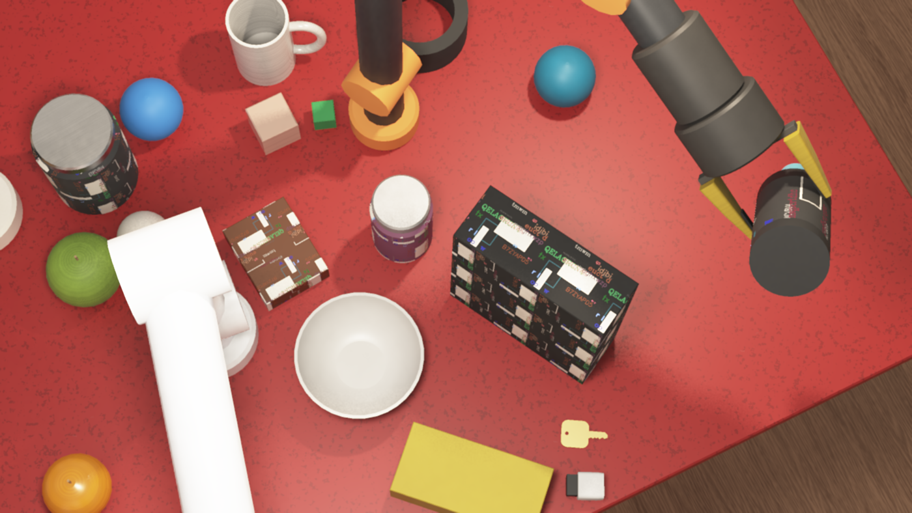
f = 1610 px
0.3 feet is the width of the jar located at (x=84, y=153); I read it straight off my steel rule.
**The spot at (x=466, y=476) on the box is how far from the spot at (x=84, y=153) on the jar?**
1.7 feet

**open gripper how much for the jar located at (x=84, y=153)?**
0.3 feet

